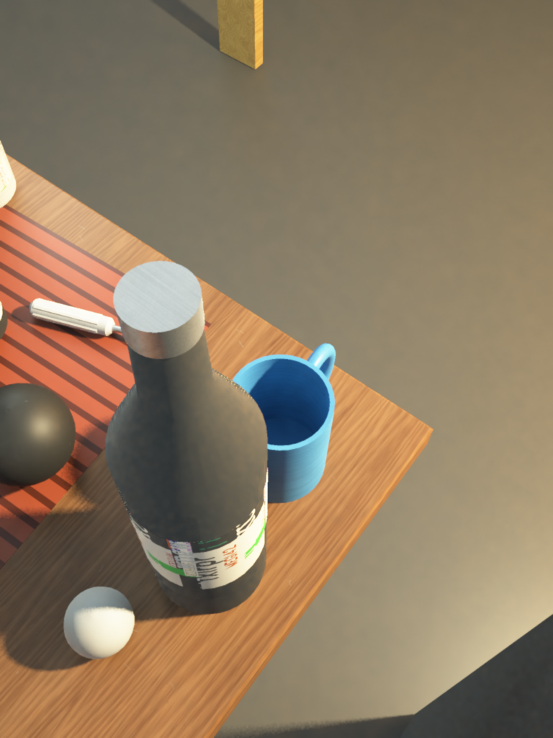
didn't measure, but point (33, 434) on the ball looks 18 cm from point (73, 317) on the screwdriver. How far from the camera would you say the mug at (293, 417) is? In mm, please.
568 mm
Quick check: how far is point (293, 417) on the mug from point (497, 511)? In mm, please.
1080 mm
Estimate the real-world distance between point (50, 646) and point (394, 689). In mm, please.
1012 mm
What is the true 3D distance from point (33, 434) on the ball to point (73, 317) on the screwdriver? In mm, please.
133 mm
